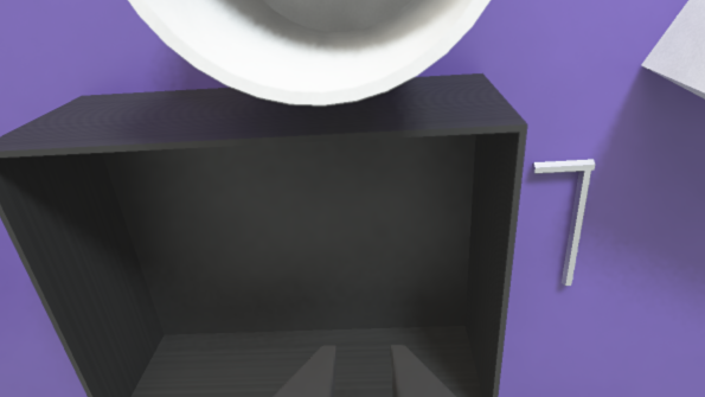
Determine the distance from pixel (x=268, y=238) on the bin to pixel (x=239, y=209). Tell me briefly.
About 20 millimeters, straight-line.
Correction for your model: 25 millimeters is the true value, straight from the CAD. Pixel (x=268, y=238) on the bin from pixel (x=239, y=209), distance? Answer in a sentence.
I'll go with the given 25 millimeters.
